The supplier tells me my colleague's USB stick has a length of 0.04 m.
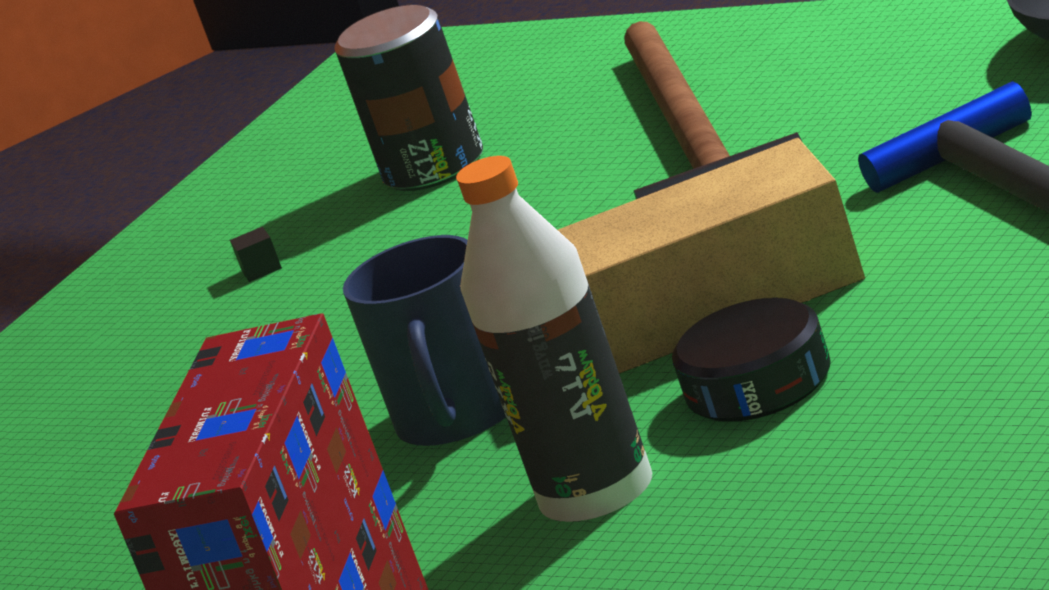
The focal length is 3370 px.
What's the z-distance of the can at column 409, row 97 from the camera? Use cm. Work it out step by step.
Actual span ≈ 12.5 cm
Opposite edges: (378, 13), (441, 183)
Span in the image = sqrt((441 - 378)^2 + (183 - 13)^2) = 181 px
Depth = focal length * actual span / span in the image = 3370 * 12.5 / 181 = 232.7 cm
